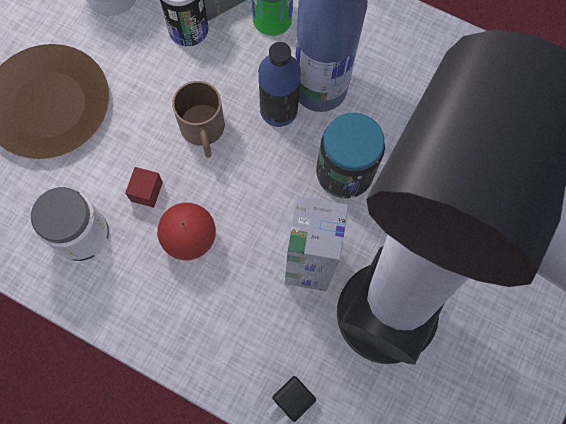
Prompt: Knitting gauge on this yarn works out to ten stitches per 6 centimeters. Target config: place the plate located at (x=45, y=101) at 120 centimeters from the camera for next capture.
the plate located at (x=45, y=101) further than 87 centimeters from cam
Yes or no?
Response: yes

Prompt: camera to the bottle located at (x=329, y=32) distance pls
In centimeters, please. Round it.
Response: 82 centimeters

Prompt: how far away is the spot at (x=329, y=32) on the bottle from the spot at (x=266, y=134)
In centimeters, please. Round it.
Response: 25 centimeters

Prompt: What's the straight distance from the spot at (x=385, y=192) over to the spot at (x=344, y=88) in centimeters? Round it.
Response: 65 centimeters

